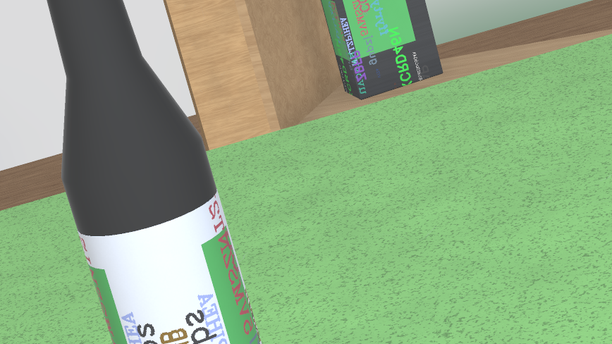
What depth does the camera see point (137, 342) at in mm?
I'd say 780 mm.
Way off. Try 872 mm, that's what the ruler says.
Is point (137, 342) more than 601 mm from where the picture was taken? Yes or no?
Yes
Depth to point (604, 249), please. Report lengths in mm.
The depth is 1054 mm.
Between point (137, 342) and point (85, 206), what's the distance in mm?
I get 67 mm.
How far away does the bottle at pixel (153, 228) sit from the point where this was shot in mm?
It's 853 mm away.
